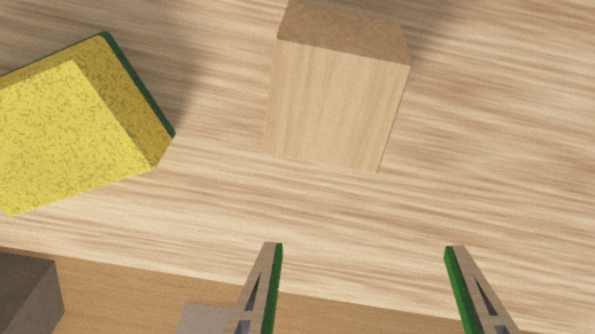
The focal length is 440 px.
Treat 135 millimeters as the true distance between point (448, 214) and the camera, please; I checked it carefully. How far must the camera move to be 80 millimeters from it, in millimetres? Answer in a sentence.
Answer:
Going by the figure you gave, it's 55 millimeters.
